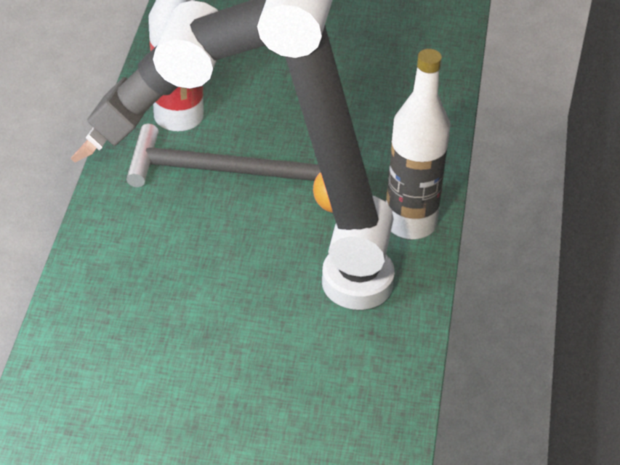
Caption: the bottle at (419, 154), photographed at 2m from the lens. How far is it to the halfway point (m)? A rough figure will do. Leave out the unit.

1

